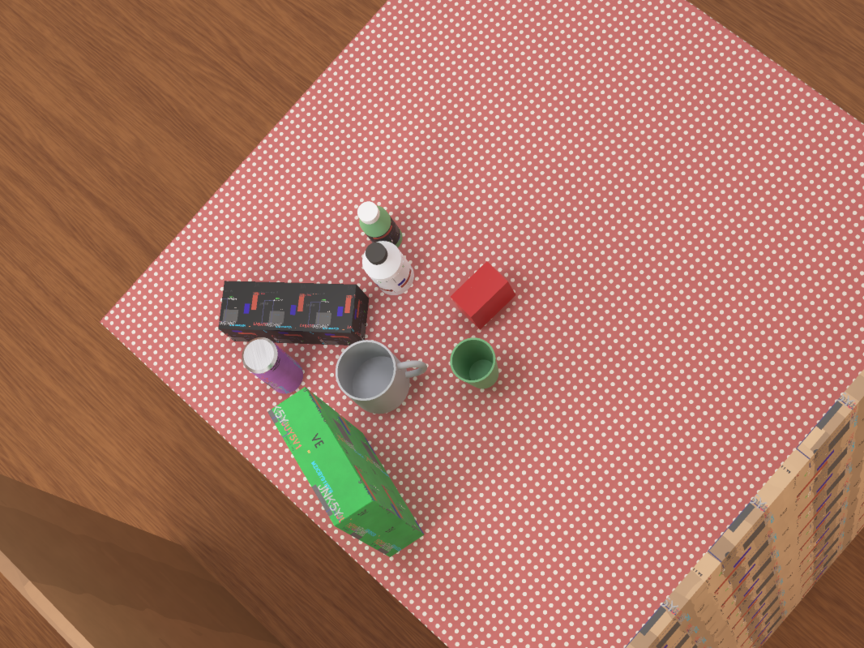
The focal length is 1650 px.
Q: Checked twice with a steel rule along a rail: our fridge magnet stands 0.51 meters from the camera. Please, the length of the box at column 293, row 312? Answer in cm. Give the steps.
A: Distance from the camera ≈ 242.4 cm
Edges: (220, 310), (366, 315)
Size in pixels = √((366 − 220)² + (315 − 310)²) = 146 px
Physical size = distance from the camera × size in pixels ÷ focal length = 242.4 × 146 ÷ 1650 = 21.4 cm
